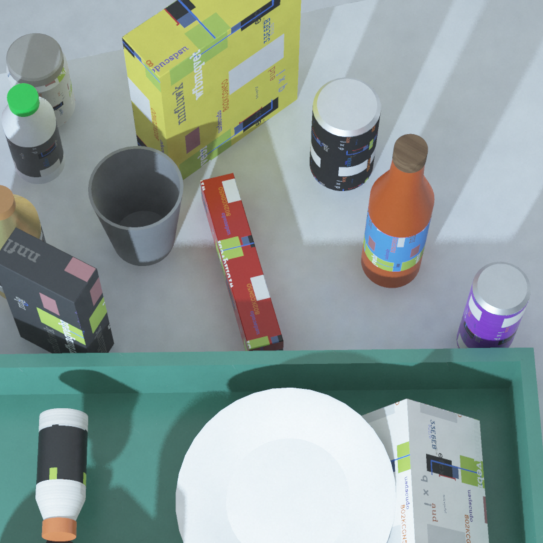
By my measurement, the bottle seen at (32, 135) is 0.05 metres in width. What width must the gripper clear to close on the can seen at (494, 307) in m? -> 0.05 metres
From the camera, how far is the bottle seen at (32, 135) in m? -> 1.46 metres
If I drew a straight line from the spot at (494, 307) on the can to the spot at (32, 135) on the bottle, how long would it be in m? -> 0.46 metres
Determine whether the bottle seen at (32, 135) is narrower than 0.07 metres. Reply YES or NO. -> YES
